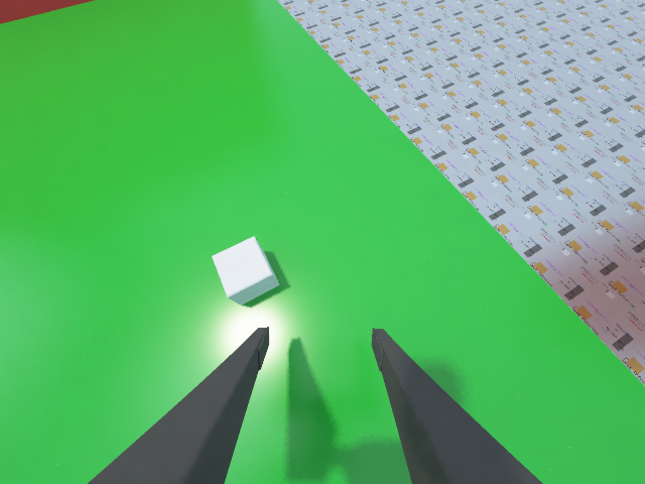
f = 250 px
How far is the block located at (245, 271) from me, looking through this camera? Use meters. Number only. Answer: 0.217
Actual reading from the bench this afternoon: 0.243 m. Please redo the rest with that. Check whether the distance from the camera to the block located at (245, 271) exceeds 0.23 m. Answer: Yep
